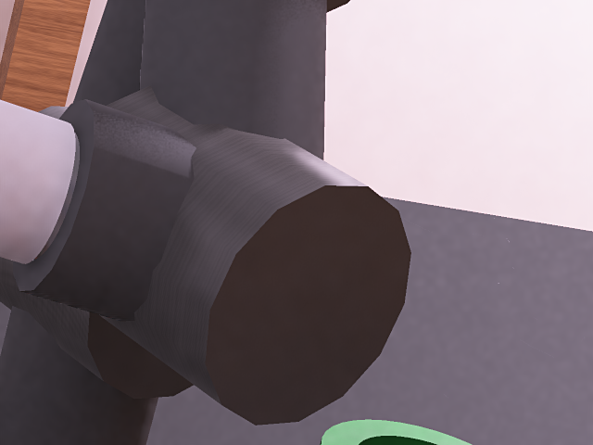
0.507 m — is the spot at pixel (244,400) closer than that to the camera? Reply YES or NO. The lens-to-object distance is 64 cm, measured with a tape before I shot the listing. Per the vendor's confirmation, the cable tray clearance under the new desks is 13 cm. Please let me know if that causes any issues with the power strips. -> NO.
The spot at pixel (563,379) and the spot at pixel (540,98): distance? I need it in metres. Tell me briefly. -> It comes to 2.091 m.
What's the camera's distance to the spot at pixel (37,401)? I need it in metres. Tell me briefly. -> It's 0.768 m away.
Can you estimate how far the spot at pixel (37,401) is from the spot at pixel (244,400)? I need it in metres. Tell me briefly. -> It comes to 0.151 m.
